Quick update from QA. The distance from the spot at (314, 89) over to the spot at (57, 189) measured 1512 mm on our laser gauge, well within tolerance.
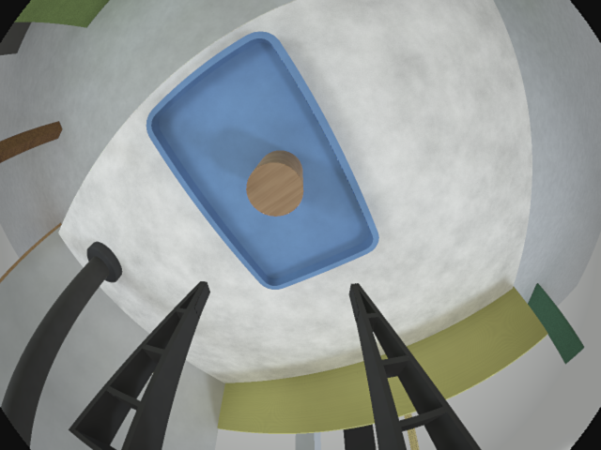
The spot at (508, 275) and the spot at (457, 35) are 402 mm apart.
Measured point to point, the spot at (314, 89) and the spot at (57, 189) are 1512 mm apart.
